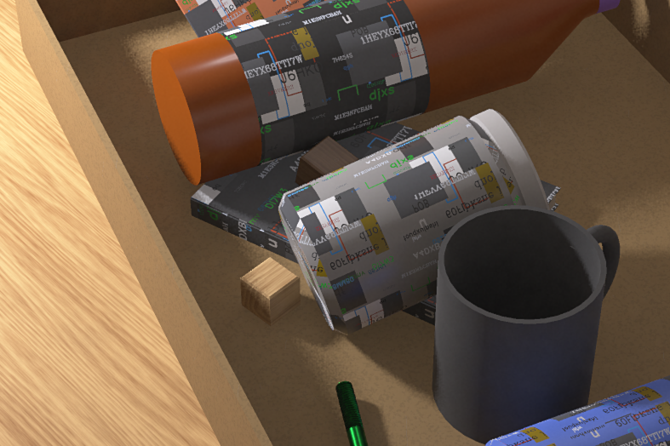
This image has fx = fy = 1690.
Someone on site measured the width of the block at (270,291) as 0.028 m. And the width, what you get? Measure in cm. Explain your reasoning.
Physical size ≈ 2.8 cm, as given
No estimate is needed, so the answer is 2.8 cm.
